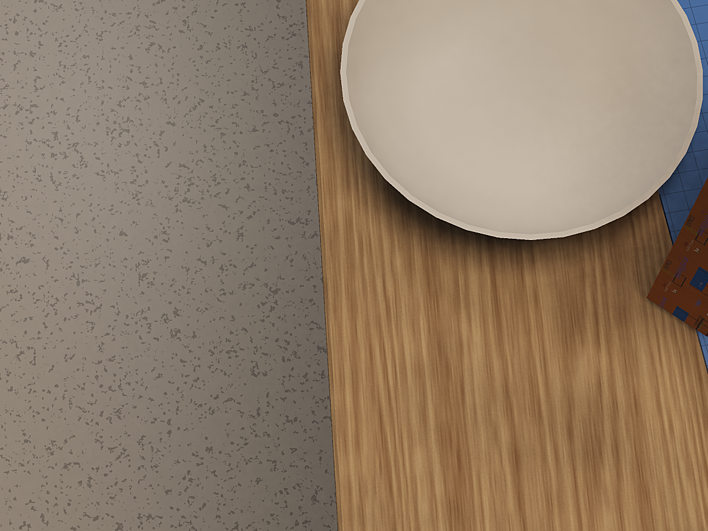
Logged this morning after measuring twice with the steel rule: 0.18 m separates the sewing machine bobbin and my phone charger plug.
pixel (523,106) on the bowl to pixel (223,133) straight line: 0.751 m
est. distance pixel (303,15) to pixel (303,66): 0.056 m
